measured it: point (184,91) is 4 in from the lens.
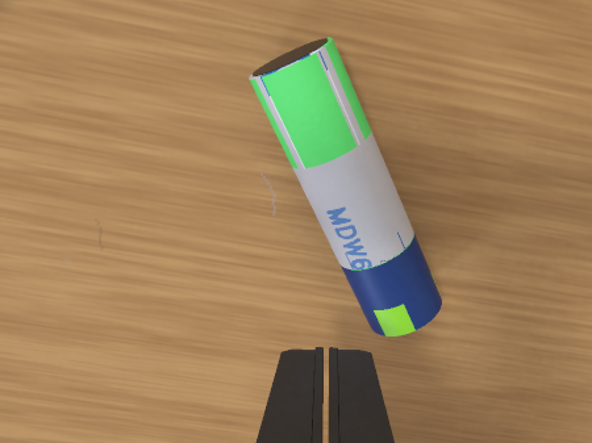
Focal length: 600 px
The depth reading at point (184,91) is 4 in.
